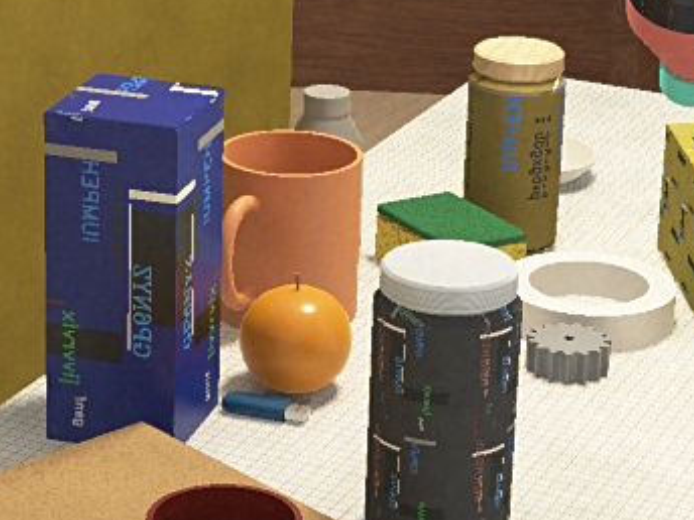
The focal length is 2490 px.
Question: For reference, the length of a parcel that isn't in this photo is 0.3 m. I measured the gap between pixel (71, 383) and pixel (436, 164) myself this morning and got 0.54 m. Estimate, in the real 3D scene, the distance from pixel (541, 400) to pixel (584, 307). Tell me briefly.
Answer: The straight-line distance between pixel (541, 400) and pixel (584, 307) is 0.09 m.

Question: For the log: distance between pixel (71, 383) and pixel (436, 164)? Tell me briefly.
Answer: The distance from pixel (71, 383) to pixel (436, 164) is 0.54 m.

